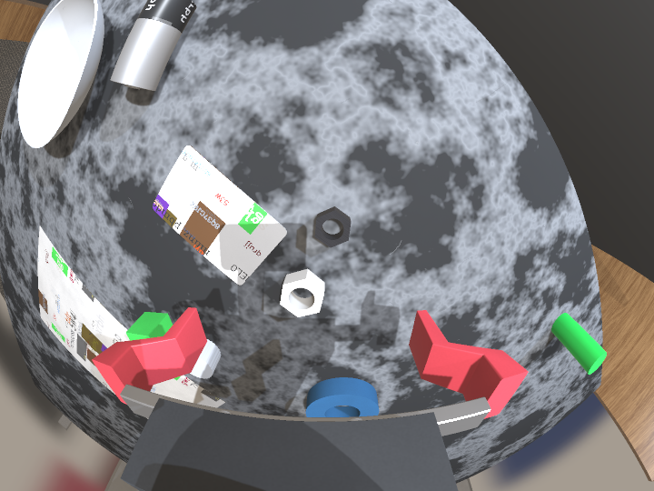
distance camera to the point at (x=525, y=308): 174 mm.
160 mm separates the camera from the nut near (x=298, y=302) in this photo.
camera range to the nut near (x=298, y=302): 160 mm.
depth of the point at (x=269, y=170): 136 mm.
